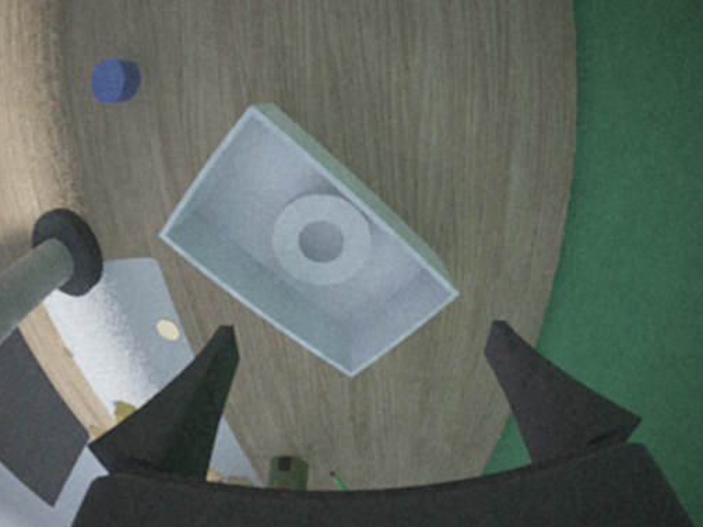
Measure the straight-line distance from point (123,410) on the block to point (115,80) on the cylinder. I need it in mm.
392 mm
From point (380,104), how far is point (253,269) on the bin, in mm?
149 mm
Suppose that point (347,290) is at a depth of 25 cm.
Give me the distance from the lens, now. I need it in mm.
250 mm
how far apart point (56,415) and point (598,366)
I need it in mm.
1033 mm
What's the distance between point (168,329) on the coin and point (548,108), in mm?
354 mm
